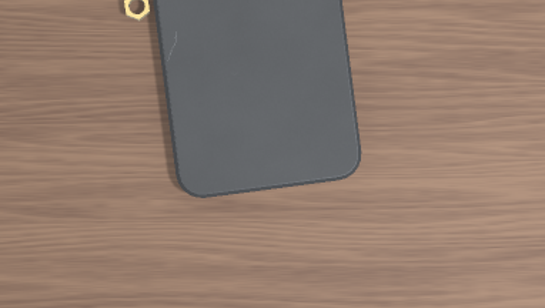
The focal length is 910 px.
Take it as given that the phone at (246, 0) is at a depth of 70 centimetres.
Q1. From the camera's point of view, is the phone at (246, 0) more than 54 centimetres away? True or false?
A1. true

